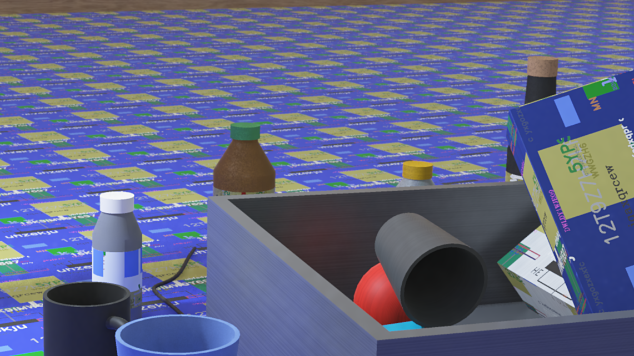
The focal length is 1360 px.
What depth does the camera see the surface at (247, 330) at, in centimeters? 110 centimetres
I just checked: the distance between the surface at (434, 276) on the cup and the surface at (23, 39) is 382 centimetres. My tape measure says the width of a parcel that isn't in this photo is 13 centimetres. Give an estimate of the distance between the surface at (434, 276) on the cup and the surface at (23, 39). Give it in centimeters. 382 centimetres
